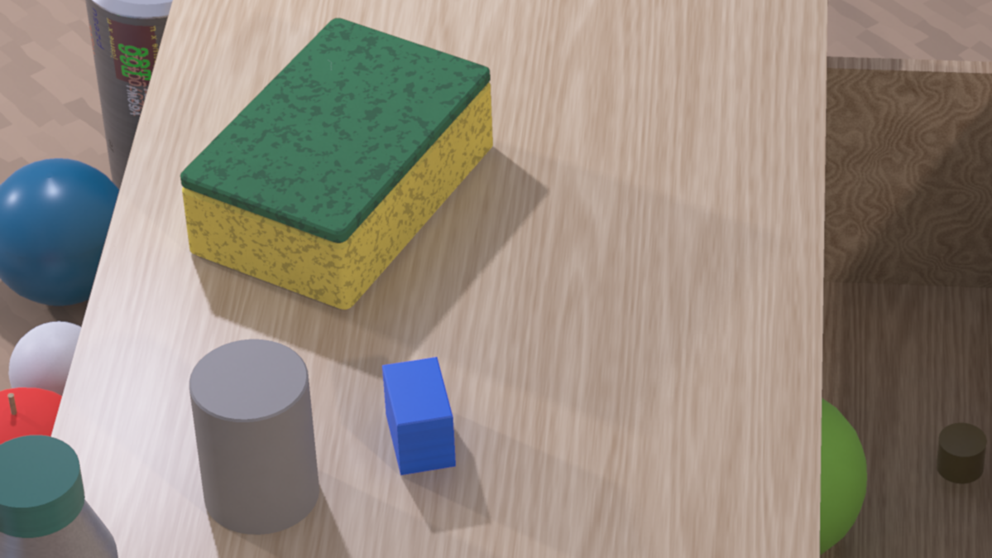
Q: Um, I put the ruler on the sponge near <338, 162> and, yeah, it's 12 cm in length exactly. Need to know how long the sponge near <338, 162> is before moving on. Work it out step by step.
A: True size = 12.0 cm (your figure)
So the length is 12.0 cm.
